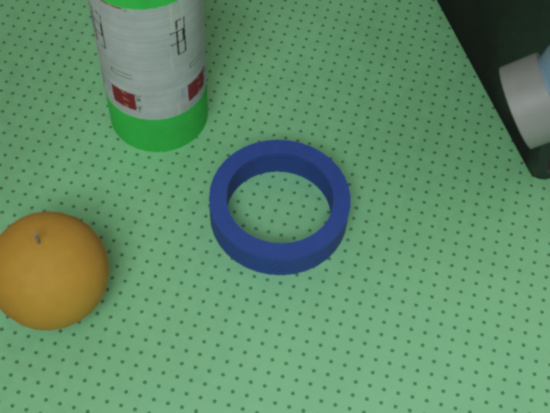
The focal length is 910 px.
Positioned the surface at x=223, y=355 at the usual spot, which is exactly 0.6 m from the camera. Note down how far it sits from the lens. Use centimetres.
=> 60 cm.
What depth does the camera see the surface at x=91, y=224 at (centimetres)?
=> ~65 cm.
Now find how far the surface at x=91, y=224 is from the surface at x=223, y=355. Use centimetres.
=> ~13.9 cm.
